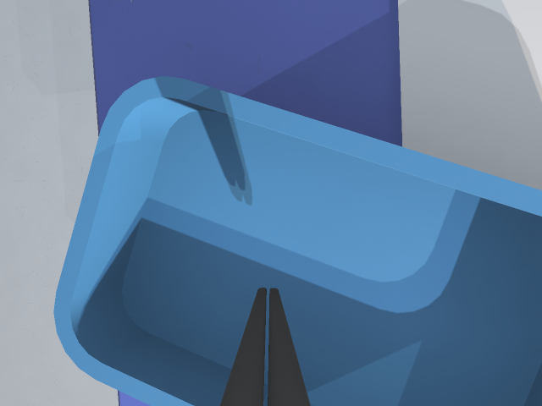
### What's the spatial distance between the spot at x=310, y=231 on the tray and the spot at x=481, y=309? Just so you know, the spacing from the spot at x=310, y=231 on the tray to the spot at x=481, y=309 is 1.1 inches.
1.1 inches

